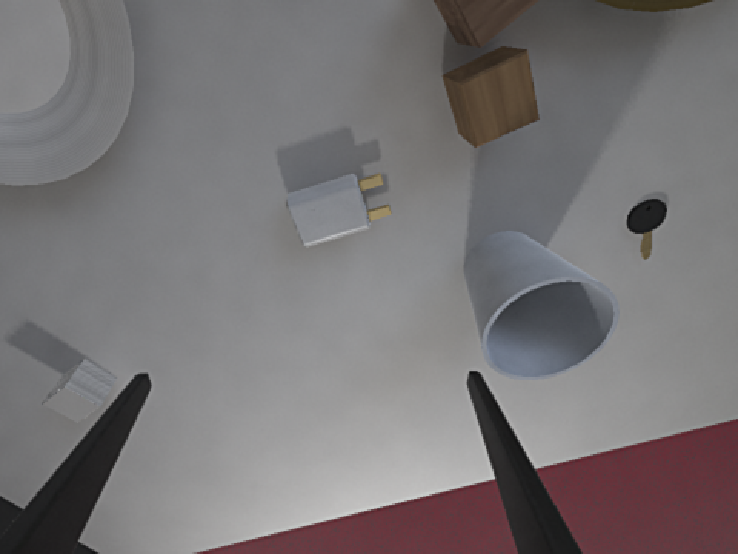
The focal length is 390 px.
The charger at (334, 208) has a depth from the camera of 249 millimeters.
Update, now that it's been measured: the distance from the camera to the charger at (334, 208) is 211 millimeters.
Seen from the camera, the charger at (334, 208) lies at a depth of 211 millimeters.
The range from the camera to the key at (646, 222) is 250 millimeters.
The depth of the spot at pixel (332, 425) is 336 millimeters.
